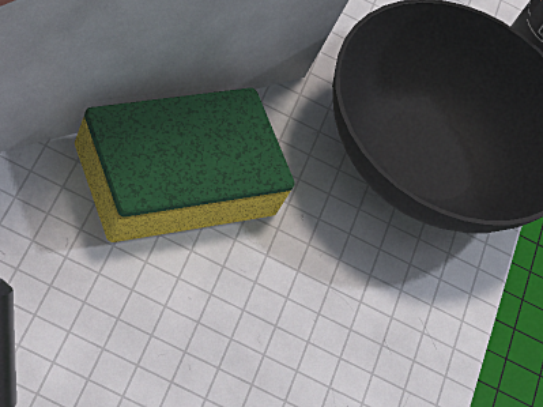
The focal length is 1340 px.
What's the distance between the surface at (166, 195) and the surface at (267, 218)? 8.3cm
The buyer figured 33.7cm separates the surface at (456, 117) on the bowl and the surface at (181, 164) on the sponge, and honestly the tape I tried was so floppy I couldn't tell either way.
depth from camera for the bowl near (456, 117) 90.3cm
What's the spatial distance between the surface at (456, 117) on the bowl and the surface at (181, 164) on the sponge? 22cm
